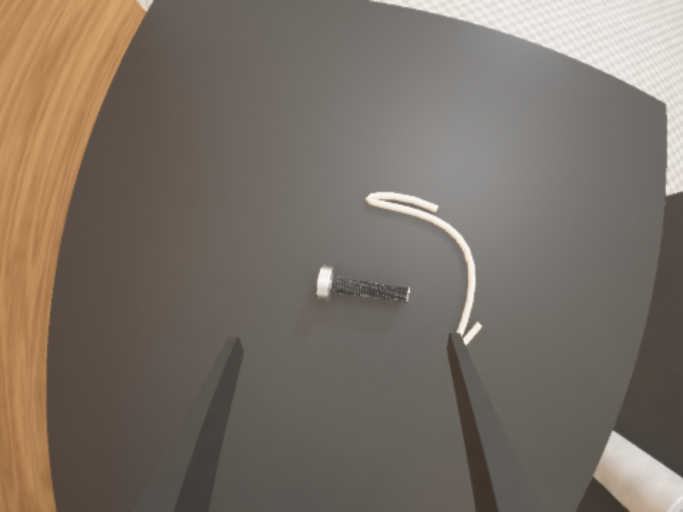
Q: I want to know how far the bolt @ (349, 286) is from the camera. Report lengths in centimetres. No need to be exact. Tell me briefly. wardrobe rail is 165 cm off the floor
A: It's 32 cm away.
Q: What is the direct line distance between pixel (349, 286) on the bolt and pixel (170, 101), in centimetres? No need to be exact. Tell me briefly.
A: Roughly 30 cm in a straight line.
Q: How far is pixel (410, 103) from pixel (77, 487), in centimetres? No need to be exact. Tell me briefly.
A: 67 cm
